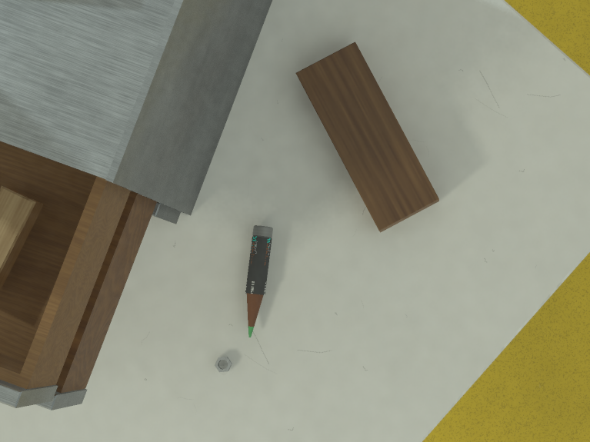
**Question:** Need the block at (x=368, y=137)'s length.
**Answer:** about 0.16 meters

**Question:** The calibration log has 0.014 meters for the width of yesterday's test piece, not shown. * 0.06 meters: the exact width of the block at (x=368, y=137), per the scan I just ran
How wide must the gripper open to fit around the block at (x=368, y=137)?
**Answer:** 0.06 meters

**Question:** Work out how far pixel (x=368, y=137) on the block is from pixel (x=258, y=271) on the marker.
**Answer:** about 0.16 meters

